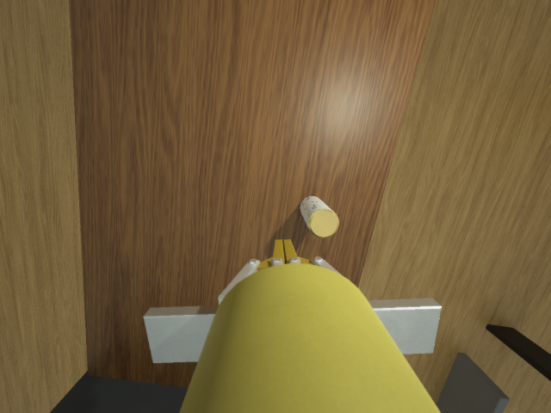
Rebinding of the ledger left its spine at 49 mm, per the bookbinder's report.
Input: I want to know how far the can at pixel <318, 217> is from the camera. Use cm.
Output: Around 35.3 cm
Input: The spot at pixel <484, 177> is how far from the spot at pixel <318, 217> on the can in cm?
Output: Around 159.8 cm
